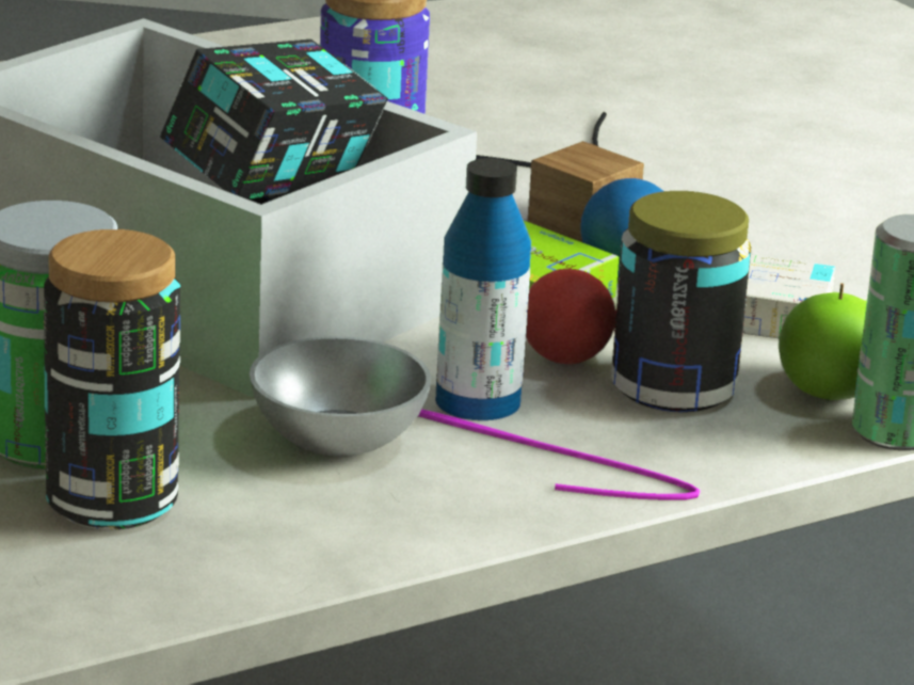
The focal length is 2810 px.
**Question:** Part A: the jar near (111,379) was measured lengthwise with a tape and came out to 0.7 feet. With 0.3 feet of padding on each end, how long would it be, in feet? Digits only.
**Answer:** 1.3

